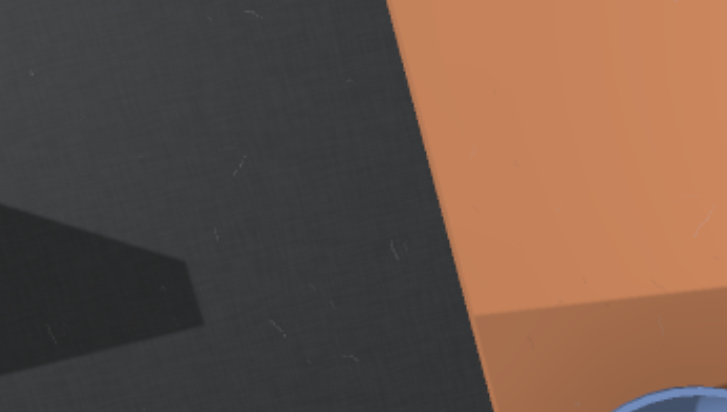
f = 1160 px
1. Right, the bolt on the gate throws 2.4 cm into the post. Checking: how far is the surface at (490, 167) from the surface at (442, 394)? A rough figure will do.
That's roughly 87 cm.
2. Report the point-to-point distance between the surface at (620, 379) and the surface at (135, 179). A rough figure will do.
They're about 89 cm apart.
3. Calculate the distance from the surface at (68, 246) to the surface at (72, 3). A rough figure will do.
Roughly 25 cm.
